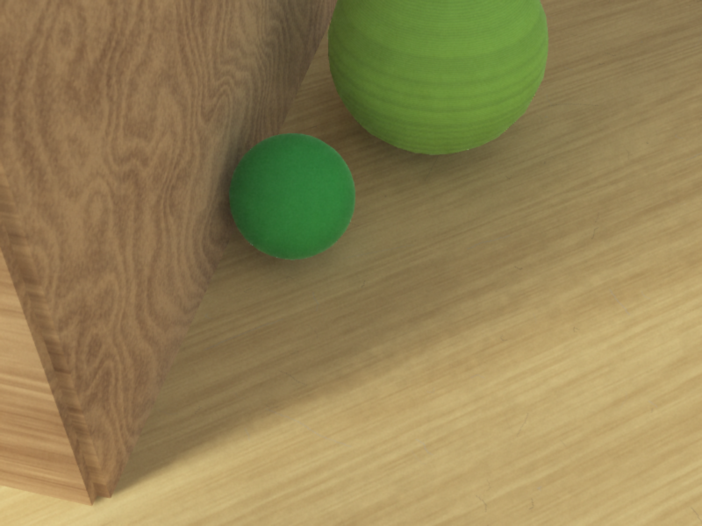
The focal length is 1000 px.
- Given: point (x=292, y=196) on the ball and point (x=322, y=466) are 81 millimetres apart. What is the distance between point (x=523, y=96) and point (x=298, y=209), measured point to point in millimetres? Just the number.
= 91
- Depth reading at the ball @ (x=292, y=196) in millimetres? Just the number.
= 301
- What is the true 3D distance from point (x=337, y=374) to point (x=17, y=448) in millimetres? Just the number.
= 93
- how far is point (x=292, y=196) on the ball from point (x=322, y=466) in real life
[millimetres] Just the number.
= 81
